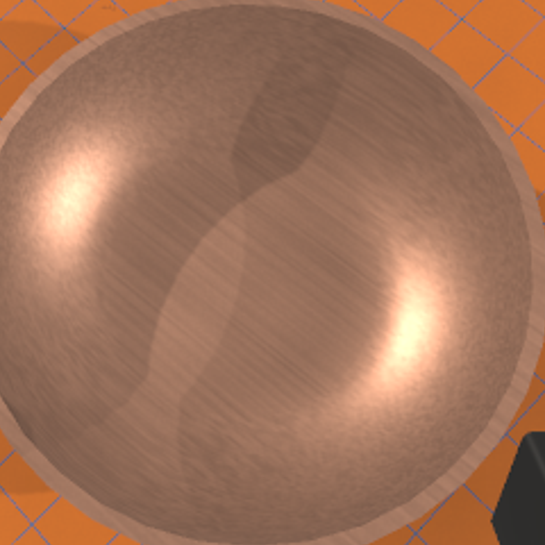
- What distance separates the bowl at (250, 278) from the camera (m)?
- 0.174 m
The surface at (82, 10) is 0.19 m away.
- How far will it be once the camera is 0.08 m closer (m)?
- 0.11 m
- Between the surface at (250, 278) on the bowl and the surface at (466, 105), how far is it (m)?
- 0.056 m
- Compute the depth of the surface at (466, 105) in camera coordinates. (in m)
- 0.156 m
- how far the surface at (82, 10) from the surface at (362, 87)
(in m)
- 0.074 m
